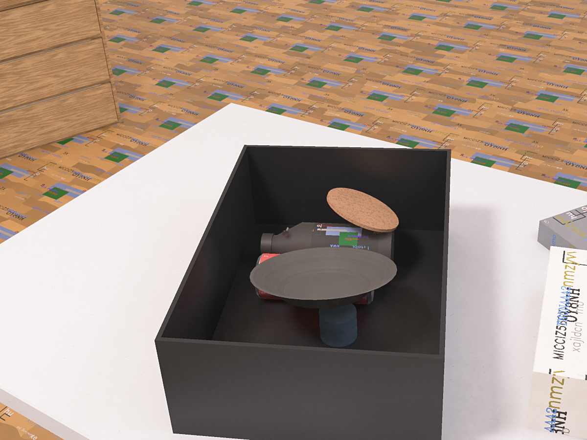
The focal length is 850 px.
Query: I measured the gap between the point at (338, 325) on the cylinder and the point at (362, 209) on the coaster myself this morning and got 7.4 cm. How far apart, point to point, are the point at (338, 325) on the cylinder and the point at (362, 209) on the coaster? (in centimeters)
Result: 7.4 cm
